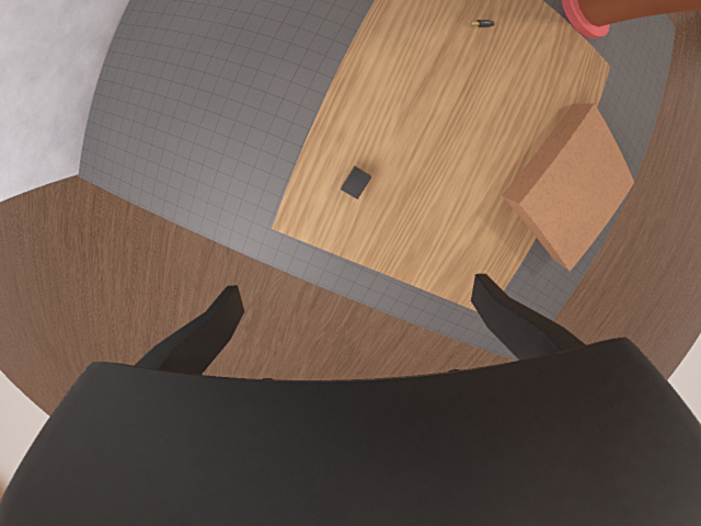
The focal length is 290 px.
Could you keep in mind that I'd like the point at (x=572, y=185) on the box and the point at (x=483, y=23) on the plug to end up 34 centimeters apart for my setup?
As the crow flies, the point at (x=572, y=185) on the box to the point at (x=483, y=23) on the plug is 23 centimeters.
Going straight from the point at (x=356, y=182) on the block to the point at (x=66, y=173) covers 49 centimeters.
